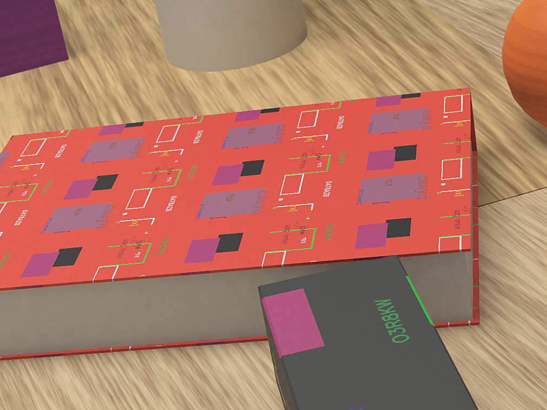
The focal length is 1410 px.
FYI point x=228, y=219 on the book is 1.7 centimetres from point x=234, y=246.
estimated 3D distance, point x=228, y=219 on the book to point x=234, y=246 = 1.7 centimetres
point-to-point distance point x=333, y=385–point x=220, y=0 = 28.3 centimetres
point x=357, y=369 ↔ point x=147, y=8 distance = 38.6 centimetres
